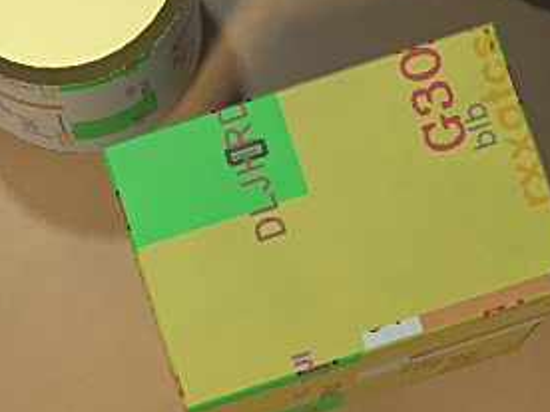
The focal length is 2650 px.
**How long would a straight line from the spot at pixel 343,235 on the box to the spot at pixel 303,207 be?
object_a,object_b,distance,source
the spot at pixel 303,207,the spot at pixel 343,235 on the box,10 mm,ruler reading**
It comes to 10 mm.

